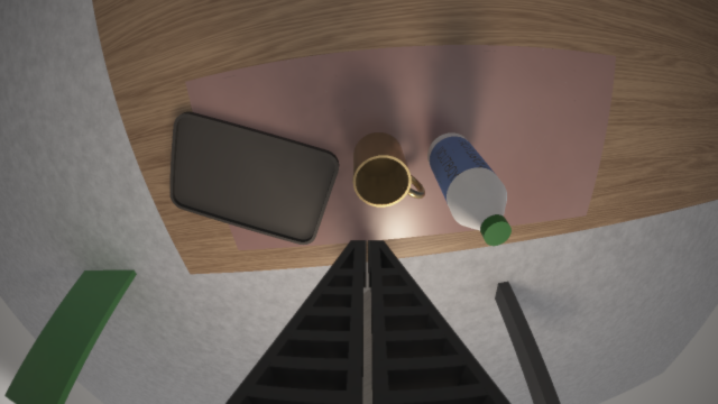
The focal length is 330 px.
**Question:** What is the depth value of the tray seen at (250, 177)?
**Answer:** 484 mm

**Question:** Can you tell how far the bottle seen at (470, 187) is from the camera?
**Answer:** 333 mm

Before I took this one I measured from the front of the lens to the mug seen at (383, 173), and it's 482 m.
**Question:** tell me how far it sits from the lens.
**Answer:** It looks closer to 482 mm, so I'd double-check that 482 m.

